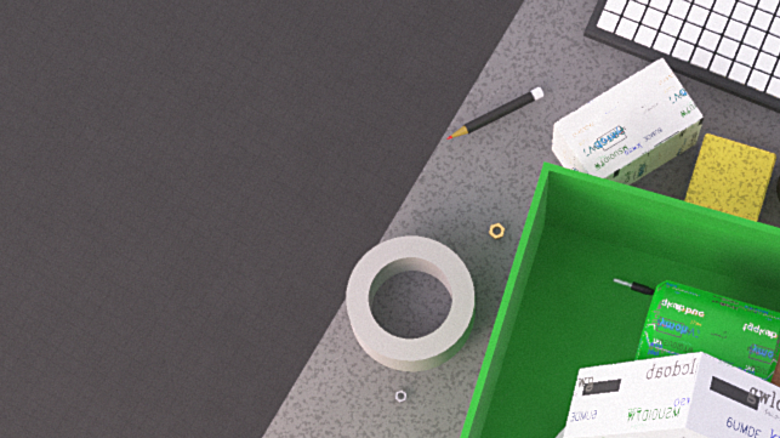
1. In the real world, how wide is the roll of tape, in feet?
approx. 0.4 ft
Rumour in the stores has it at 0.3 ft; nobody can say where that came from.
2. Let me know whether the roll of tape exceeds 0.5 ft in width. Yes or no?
no
